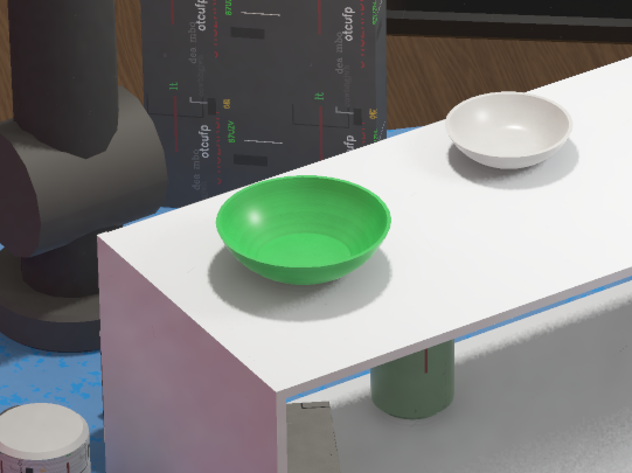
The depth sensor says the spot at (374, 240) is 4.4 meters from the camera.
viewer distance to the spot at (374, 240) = 4.4 meters
